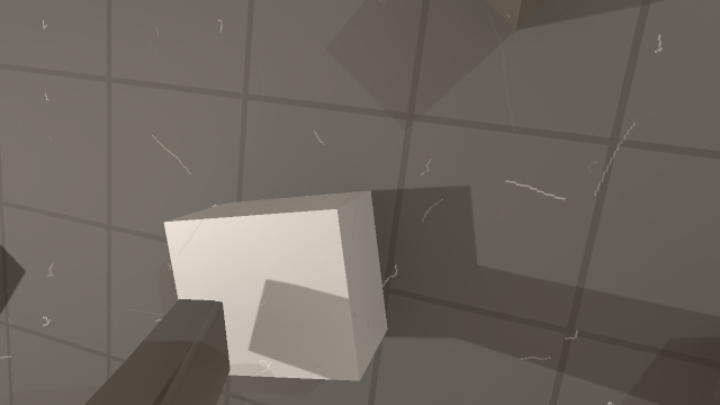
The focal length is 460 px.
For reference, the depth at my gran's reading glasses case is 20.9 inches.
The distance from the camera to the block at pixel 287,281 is 4.2 inches.
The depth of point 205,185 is 5.5 inches.
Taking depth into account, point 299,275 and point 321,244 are 0.4 inches apart.
